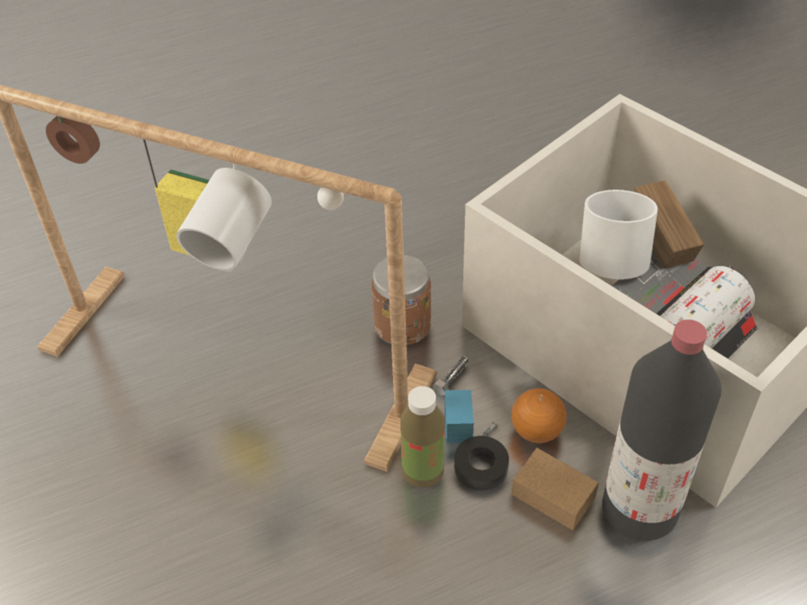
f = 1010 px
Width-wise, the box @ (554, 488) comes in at 6.1 cm.
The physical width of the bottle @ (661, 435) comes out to 8.4 cm.
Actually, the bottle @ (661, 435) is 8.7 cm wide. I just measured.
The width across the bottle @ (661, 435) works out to 8.7 cm.
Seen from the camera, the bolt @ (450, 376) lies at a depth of 132.9 cm.
